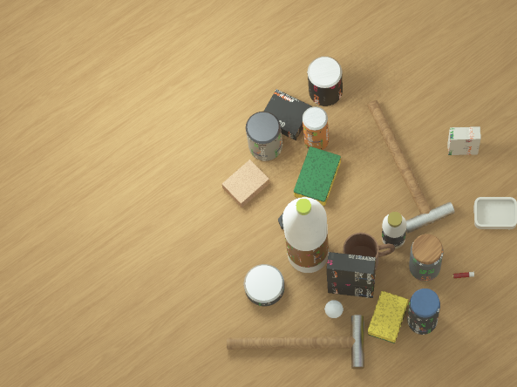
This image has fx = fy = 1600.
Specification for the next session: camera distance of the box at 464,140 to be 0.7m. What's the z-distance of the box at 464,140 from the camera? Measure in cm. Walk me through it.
True size ≈ 6.6 cm
Edge pixels: (448, 141), (479, 140)
Apparent size = √((479 - 448)² + (141 - 140)²) = 31 px
Depth = focal length × true size / apparent size = 1600 × 6.6 / 31 = 340.6 cm
